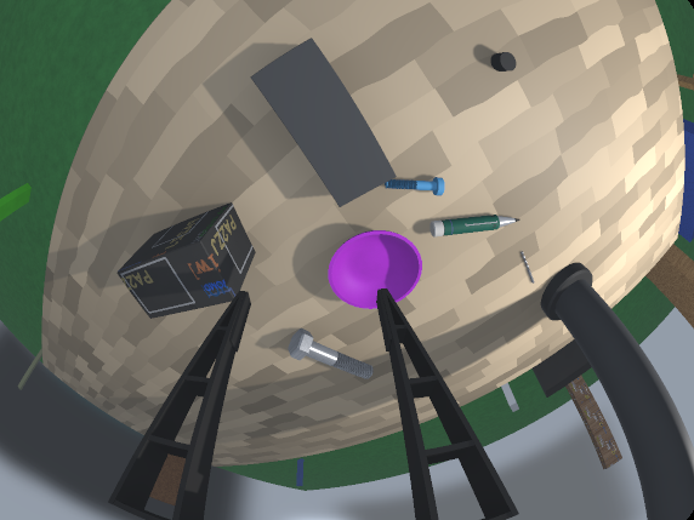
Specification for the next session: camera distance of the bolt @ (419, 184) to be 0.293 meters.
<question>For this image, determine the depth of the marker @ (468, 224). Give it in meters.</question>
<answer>about 0.226 meters</answer>
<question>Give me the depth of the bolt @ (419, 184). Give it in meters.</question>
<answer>about 0.207 meters</answer>
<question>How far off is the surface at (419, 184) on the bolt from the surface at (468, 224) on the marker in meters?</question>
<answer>about 0.062 meters</answer>
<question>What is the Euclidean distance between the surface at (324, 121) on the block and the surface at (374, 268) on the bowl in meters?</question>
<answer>about 0.143 meters</answer>
